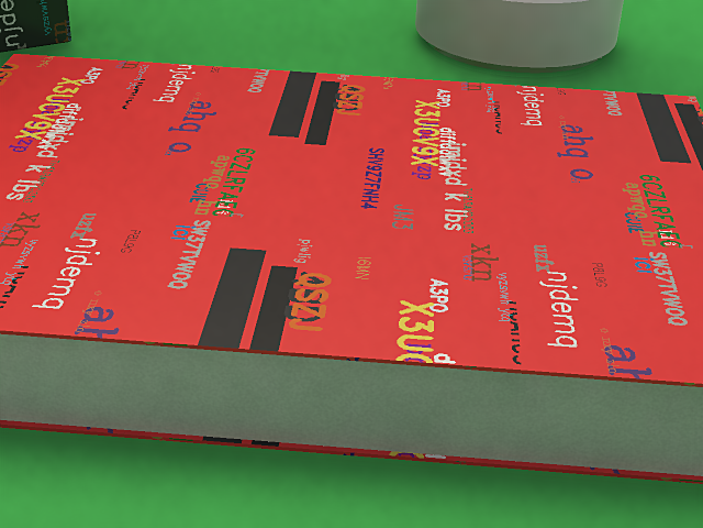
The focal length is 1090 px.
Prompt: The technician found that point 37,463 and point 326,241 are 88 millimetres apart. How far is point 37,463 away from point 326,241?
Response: 88 millimetres

